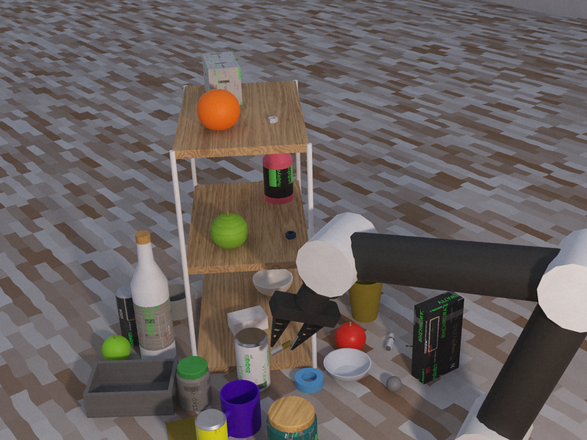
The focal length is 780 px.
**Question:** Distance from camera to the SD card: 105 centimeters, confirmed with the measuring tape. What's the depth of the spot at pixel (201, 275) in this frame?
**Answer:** 200.9 centimeters

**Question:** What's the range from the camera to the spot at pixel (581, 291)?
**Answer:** 105.7 centimeters

